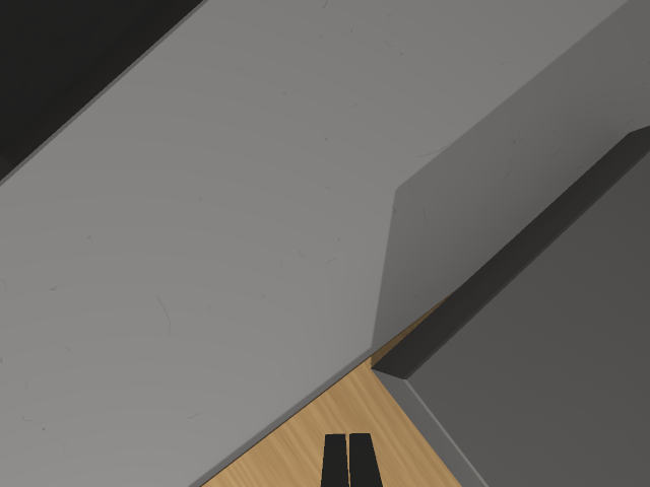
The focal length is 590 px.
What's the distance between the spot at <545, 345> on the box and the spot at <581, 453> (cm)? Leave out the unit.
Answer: 4.2
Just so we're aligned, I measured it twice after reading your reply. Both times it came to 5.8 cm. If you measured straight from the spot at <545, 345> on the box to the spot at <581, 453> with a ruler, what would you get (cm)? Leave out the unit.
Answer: 5.8
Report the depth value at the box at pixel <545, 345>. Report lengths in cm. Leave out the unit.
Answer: 30.2
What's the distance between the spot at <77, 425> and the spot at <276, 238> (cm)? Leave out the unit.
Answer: 13.3
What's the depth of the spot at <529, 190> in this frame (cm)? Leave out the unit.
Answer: 36.4
